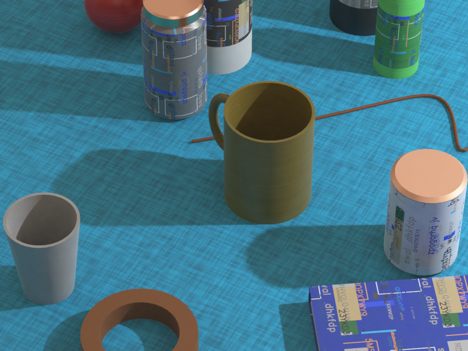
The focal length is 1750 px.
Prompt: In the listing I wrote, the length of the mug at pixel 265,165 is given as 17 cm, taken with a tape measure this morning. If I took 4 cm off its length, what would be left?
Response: 13 cm.

